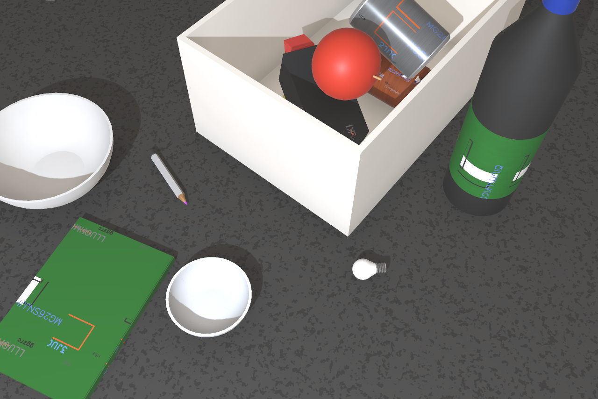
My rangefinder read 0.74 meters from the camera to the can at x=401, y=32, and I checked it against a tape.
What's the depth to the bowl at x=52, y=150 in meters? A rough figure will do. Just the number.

0.82

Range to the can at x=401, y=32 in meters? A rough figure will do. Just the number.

0.74

